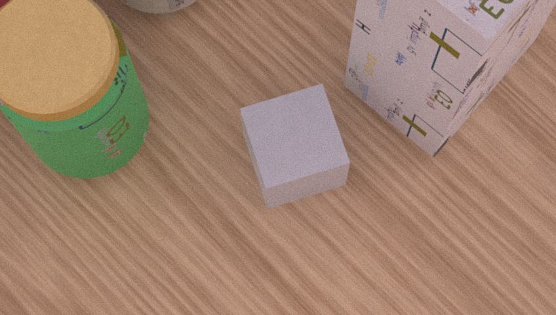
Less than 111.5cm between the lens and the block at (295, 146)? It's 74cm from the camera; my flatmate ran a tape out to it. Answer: yep
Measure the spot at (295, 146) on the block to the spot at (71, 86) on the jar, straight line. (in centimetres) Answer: 16.4cm
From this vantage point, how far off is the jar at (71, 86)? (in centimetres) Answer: 65.8cm from the camera.
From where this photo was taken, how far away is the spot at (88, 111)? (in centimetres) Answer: It's 67.7cm away.
